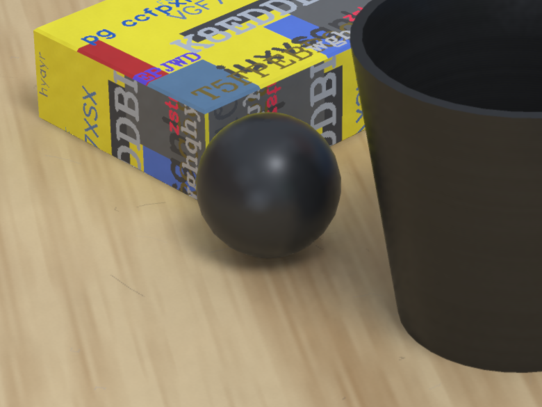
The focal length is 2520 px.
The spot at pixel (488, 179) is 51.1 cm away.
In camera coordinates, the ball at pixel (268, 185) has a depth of 56.4 cm.
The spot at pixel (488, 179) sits 51.1 cm from the camera.
